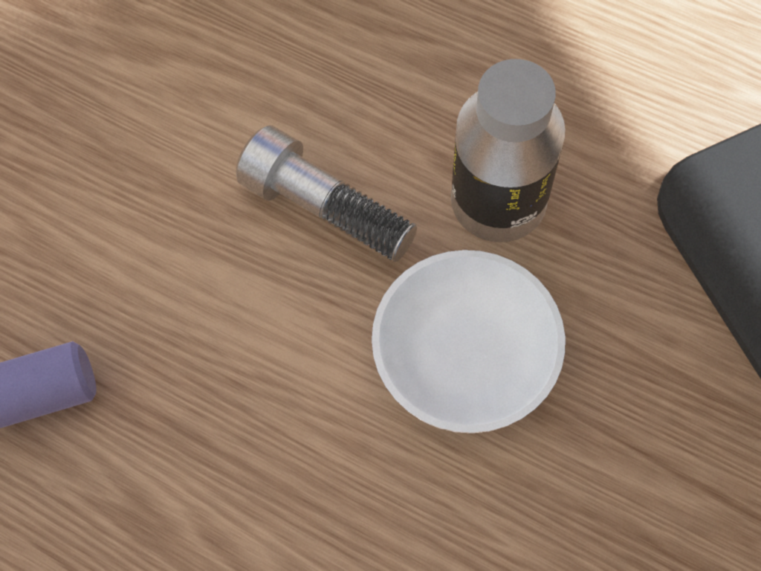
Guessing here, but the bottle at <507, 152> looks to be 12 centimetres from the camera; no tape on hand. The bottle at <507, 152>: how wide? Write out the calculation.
Distance ≈ 44.9 cm
Edge pixels: (455, 137), (557, 163)
Span in the image = √((557 - 455)² + (163 - 137)²) = 105 px
Focal length ≈ 1100 px
Actual span = distance × span in the image / focal length = 44.9 × 105 / 1100 = 4.3 cm
